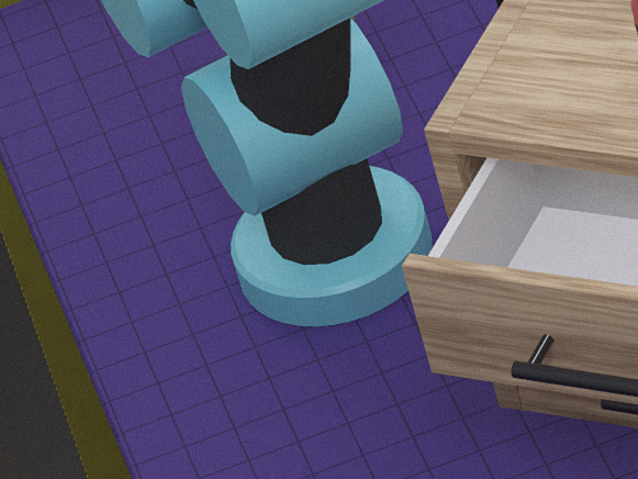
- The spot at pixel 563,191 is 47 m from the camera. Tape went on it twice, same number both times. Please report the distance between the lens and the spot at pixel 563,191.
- 47 m can't be right. It looks like about 3.23 m.
